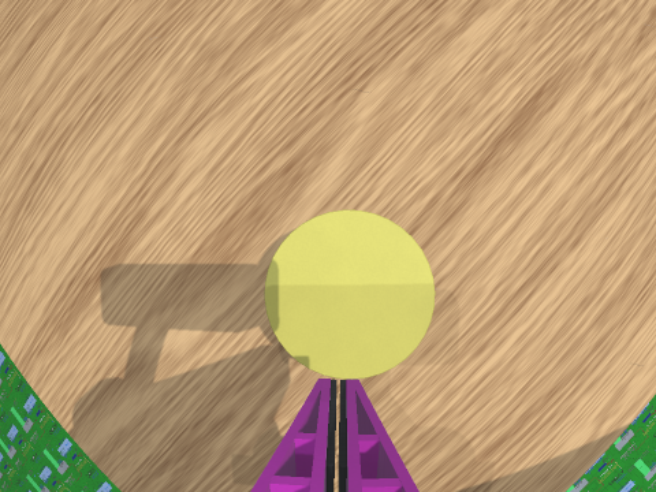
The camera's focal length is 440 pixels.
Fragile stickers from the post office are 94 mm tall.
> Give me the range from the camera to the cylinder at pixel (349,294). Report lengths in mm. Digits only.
155
